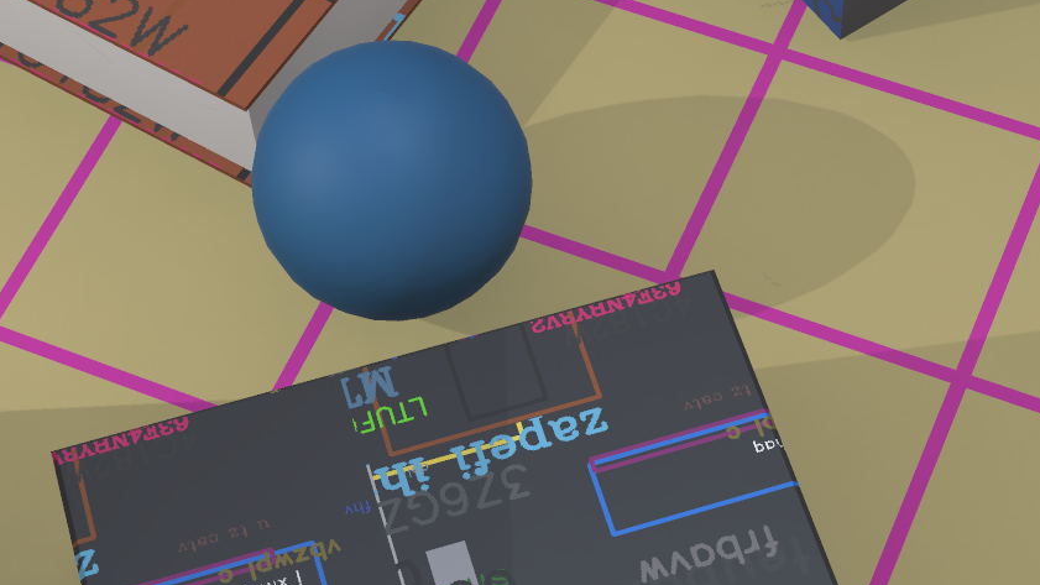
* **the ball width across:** 3.9 centimetres
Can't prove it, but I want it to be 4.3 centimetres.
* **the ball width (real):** 3.9 centimetres
